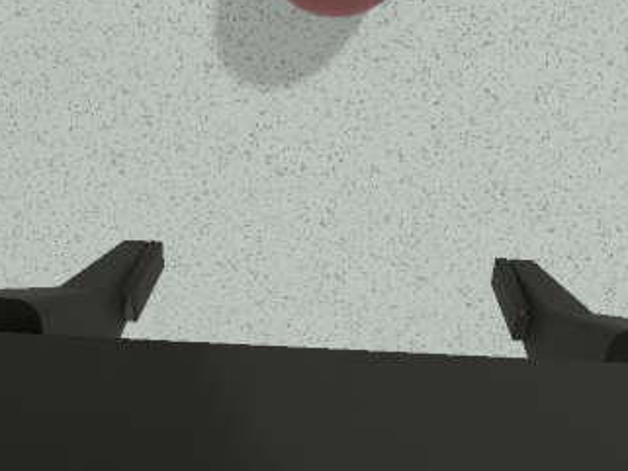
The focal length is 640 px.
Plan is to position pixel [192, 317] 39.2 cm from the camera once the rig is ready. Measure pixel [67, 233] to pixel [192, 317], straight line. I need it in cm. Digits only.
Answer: 7.5
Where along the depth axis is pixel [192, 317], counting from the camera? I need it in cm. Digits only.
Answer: 33.7
